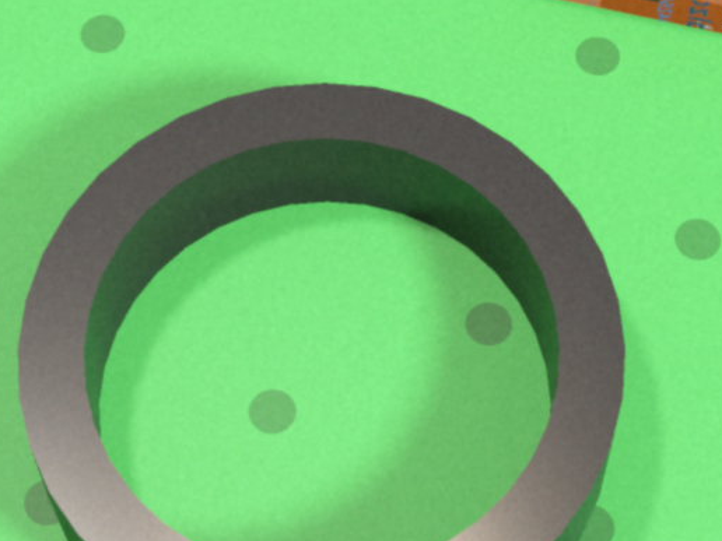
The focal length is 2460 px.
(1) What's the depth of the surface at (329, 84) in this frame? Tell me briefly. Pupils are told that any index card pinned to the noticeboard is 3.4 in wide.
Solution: Approximately 16.3 in.
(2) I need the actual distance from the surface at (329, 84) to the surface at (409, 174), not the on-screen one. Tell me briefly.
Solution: Around 0.8 in, point to point.
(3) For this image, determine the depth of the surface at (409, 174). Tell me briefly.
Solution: That's 16.4 in.
